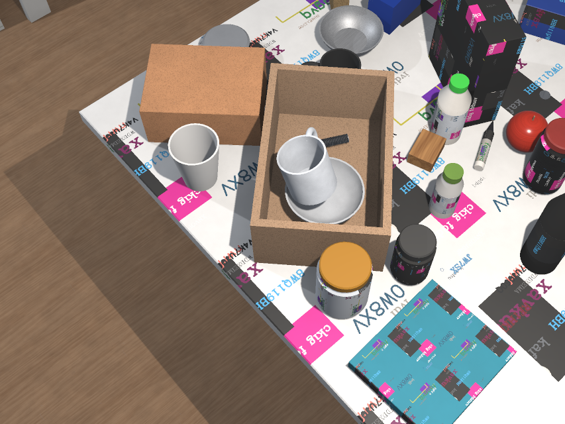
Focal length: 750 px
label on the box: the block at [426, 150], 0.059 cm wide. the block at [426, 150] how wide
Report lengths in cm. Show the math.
0.059 cm can't be right, so I'll go by the picture.
Depth ≈ 124.3 cm
Edge pixels: (414, 144), (438, 156)
Size in the image = √((438 - 414)² + (156 - 144)²) = 27 px
Actual size = depth × size in the image / focal length = 124.3 × 27 / 750 = 4.5 cm
